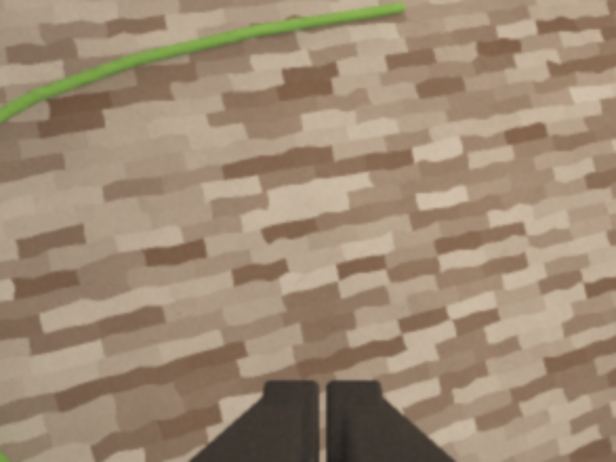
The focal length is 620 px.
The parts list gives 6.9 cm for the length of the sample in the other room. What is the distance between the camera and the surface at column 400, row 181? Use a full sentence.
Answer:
The depth of the surface at column 400, row 181 is 31.7 cm.
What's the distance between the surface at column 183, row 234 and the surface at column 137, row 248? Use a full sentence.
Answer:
In the real scene, the surface at column 183, row 234 and the surface at column 137, row 248 are separated by 2.1 cm, point to point.
